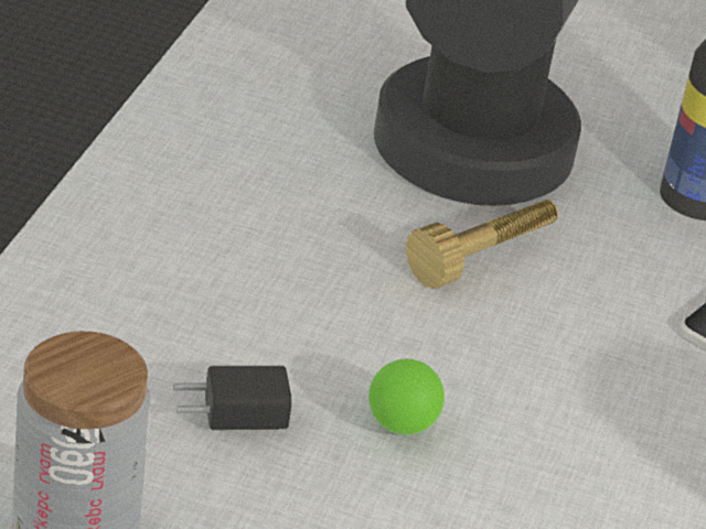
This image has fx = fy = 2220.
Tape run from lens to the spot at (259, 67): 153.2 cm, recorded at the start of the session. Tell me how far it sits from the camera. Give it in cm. 153.2 cm.
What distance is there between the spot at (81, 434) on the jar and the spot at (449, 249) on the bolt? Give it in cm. About 33.6 cm.
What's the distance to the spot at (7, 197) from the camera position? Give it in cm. About 255.6 cm.
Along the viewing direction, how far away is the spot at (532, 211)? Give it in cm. About 139.2 cm.
